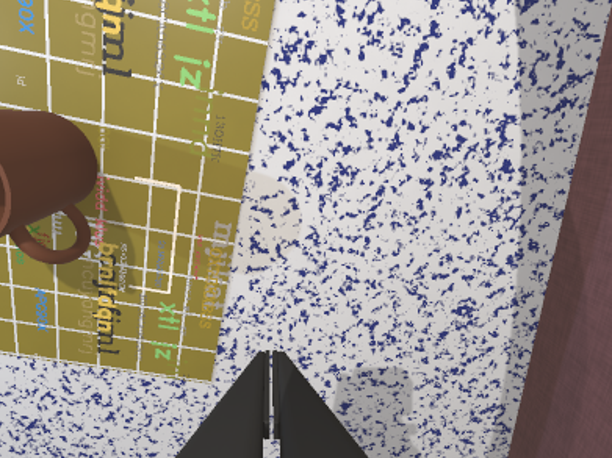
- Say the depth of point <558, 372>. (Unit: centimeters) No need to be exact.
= 44
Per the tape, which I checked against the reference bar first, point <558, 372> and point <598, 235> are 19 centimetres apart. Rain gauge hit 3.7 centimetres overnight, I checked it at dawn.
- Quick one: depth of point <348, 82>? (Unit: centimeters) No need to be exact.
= 27
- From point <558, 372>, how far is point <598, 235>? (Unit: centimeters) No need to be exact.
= 19
